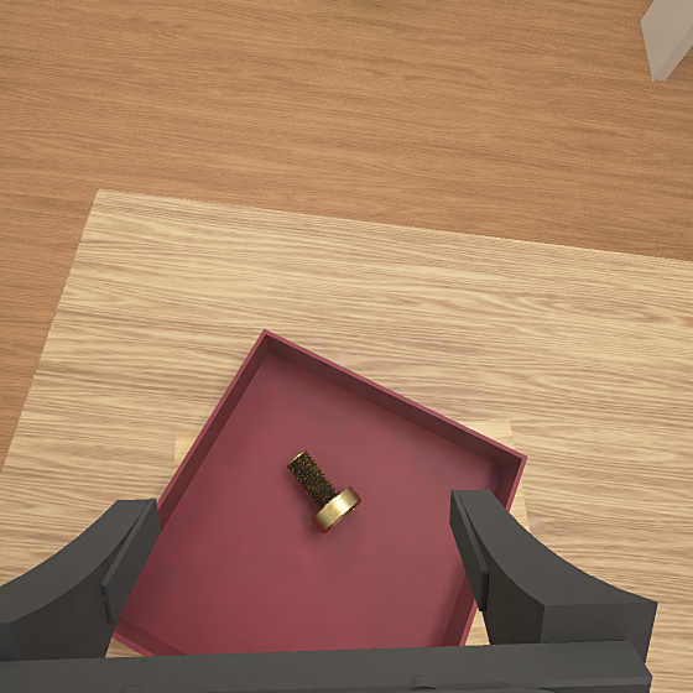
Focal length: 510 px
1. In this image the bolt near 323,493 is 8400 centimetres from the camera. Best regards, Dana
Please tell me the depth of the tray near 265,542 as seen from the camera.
About 37.7 centimetres.
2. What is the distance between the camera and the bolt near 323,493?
It looks closer to 36.9 centimetres, so I'd double-check that 8400 centimetres.
